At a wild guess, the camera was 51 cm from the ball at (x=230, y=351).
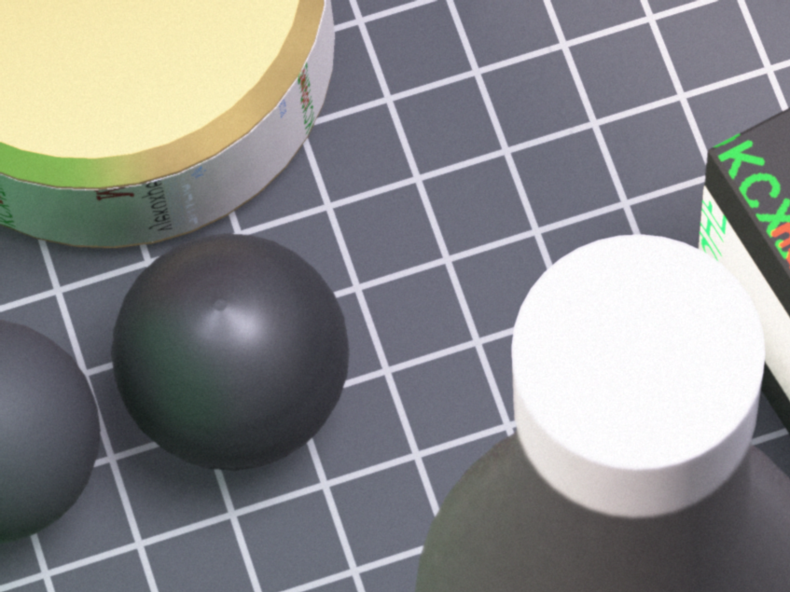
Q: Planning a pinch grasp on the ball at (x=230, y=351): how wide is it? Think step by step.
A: Depth: about 65.5 cm
Endpoints: (113, 369), (346, 334)
Apparent span = sqrt((346 - 113)^2 + (369 - 334)^2) = 236 px
Focal length: about 3670 px
Real span = depth * apparent span / focal length = 65.5 * 236 / 3670 = 4.2 cm
